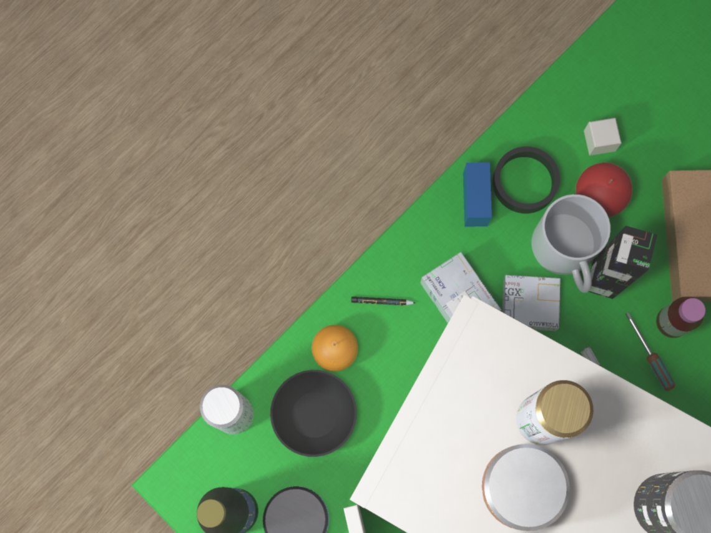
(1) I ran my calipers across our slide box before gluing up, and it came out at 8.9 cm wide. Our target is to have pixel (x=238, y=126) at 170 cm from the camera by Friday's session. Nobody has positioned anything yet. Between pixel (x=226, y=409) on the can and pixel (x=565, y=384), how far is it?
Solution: 47.6 cm.
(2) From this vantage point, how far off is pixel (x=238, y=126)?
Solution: 230.6 cm.
